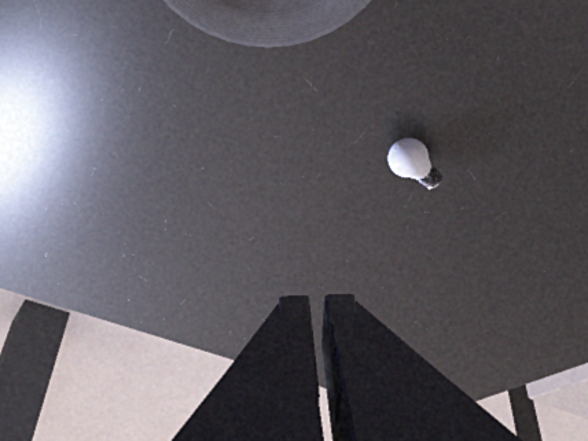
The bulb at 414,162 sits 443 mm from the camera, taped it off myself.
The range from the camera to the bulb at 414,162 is 443 mm.
